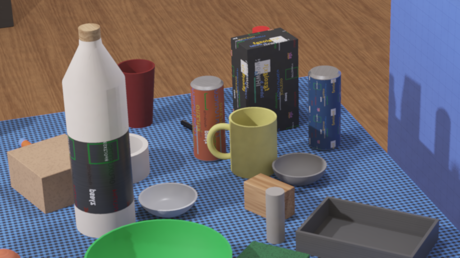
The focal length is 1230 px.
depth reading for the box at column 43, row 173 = 1.84 m
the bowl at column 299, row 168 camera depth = 1.95 m
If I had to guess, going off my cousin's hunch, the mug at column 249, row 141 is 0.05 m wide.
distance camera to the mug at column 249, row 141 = 1.91 m
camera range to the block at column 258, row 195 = 1.82 m
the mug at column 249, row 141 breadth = 0.11 m
